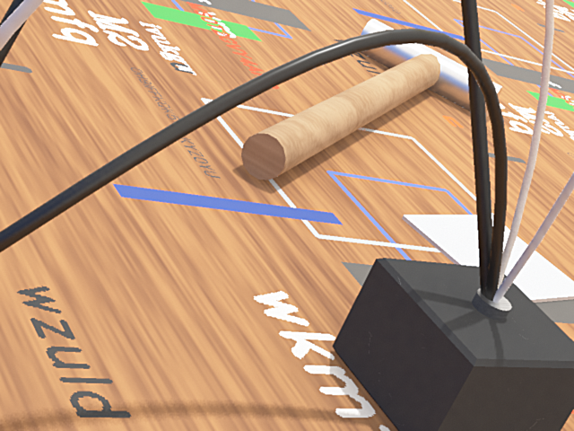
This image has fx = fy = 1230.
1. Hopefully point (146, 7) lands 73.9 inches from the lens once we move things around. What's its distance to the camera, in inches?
32.2
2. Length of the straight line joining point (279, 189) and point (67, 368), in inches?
9.3
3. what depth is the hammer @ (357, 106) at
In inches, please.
29
